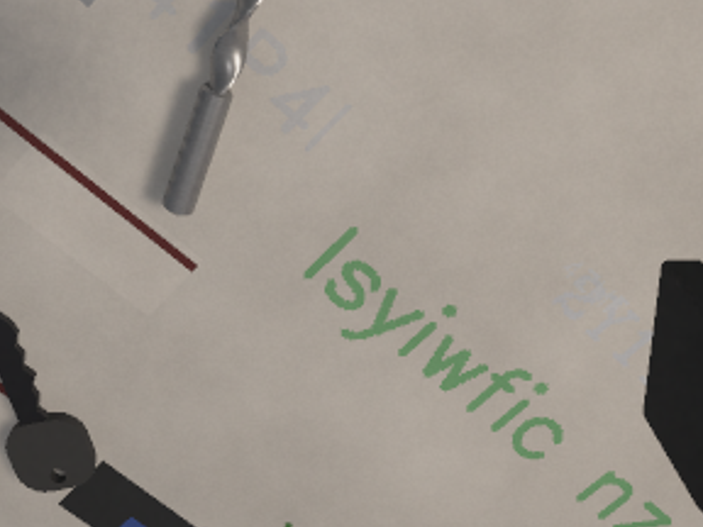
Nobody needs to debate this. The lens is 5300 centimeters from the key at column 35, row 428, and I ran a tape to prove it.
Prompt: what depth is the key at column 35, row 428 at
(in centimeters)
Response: That 5300 centimeters doesn't fit this picture. I'd estimate 23.2 centimeters.

